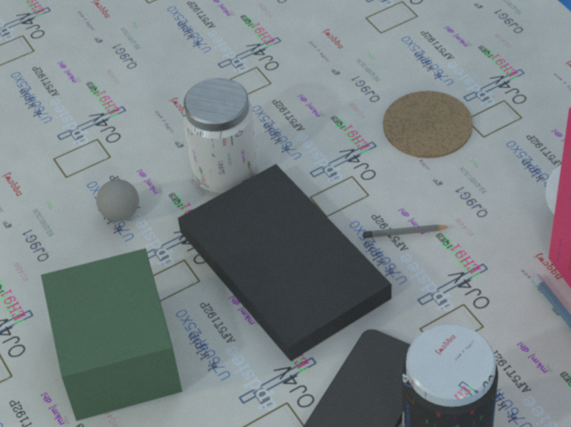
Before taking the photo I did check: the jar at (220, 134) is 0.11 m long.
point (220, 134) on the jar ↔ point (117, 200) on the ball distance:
0.12 m
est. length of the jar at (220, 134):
0.11 m
